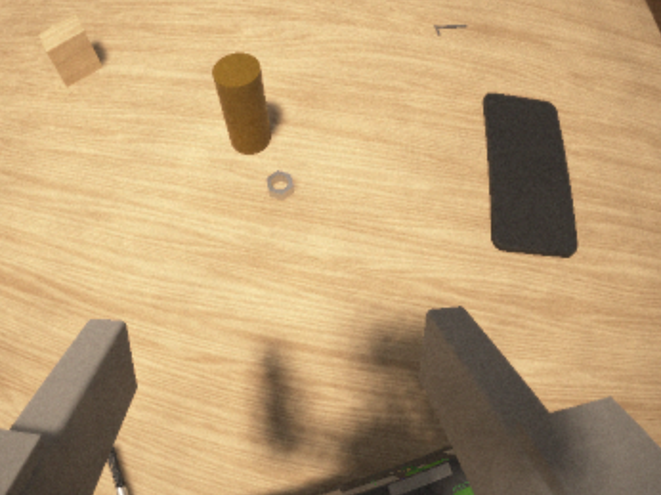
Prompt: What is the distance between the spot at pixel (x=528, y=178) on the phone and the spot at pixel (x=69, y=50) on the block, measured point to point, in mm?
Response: About 431 mm.

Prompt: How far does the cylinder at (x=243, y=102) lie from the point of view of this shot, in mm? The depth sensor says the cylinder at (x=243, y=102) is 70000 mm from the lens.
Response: Roughly 320 mm. The 70000 mm figure must have the wrong number or unit.

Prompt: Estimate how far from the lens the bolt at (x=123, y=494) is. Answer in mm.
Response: I'd estimate 262 mm.

